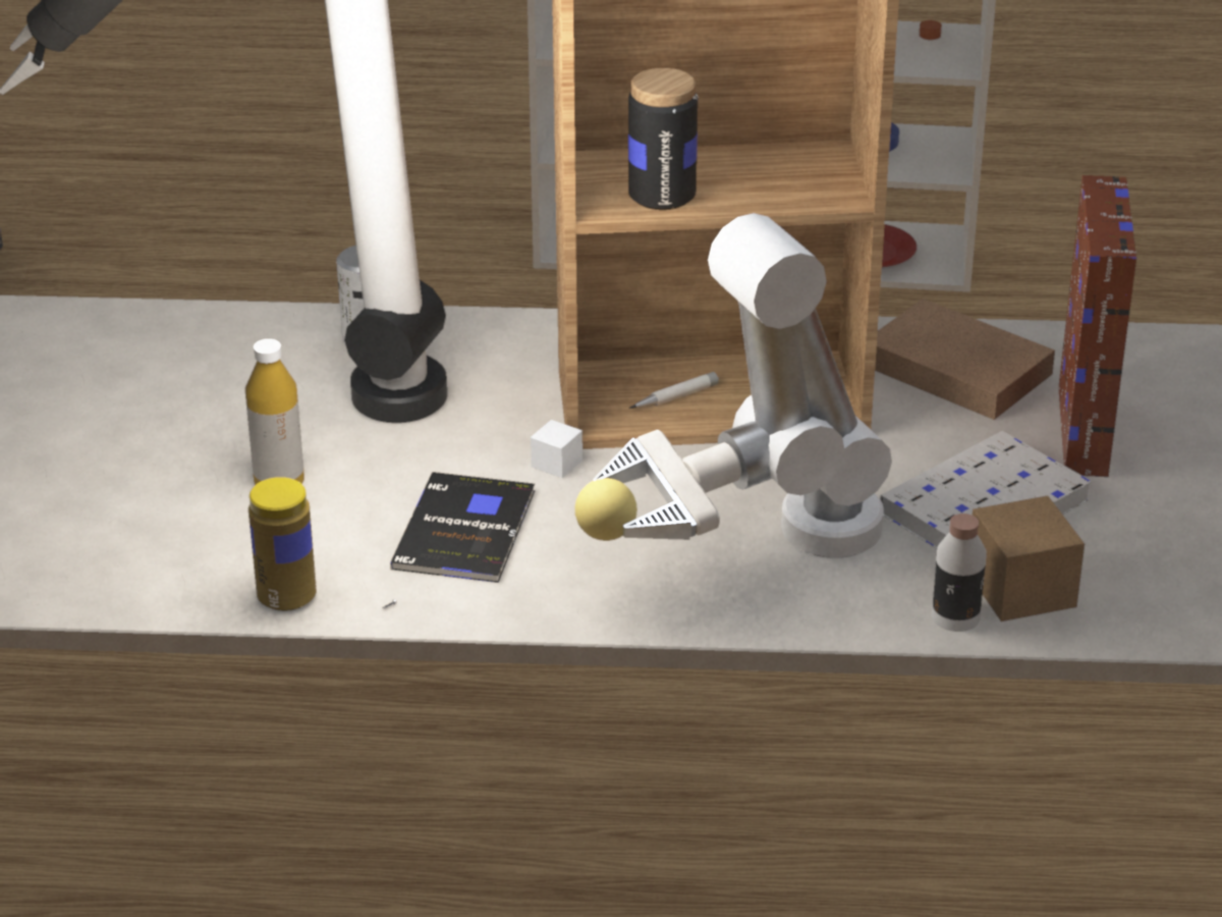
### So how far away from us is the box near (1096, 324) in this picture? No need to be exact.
2.9 m.

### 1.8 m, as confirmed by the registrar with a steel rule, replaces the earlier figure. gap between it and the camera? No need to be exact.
1.8 m.

